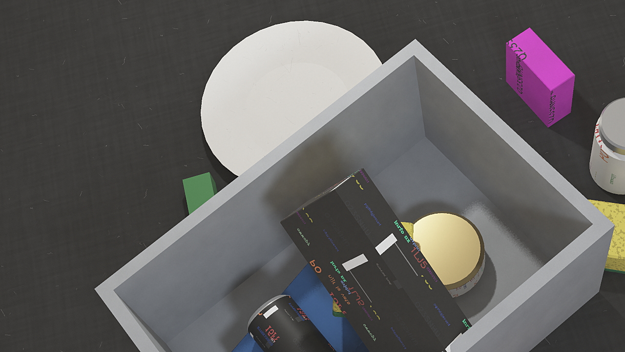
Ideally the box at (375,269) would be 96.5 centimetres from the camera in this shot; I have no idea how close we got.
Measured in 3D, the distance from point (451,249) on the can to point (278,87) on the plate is 29.3 centimetres.
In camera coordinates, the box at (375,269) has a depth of 87.8 centimetres.
